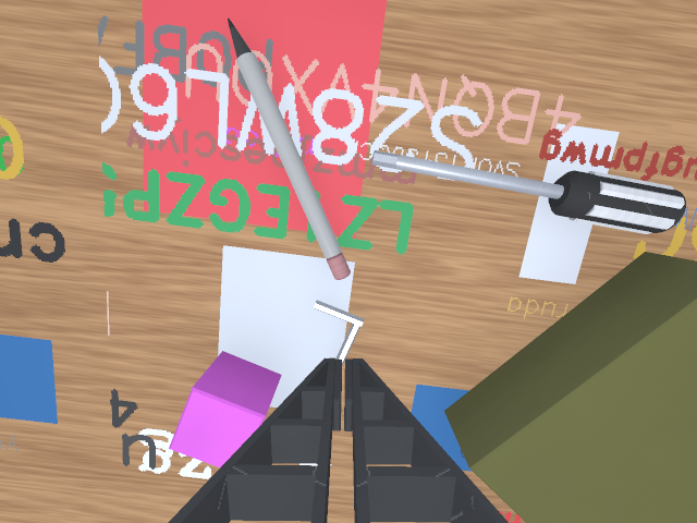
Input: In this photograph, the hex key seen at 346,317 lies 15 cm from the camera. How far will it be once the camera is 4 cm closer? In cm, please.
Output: 11 cm.
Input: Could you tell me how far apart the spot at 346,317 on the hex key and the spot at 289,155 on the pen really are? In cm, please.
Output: About 7.9 cm.
